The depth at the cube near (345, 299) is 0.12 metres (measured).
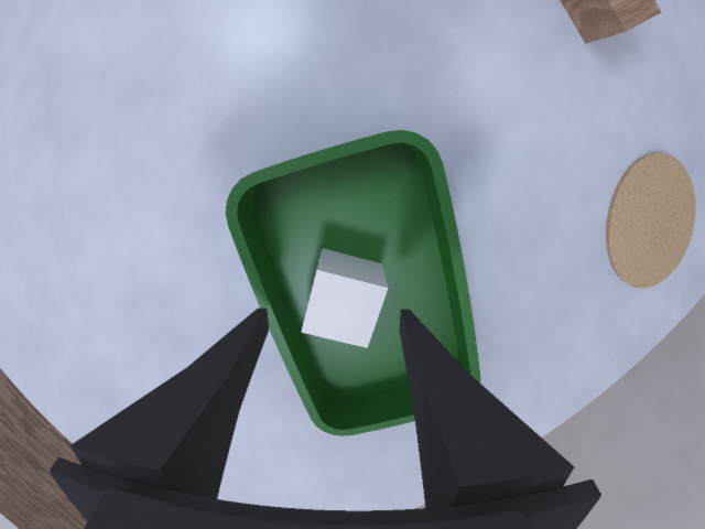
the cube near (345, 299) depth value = 0.12 metres
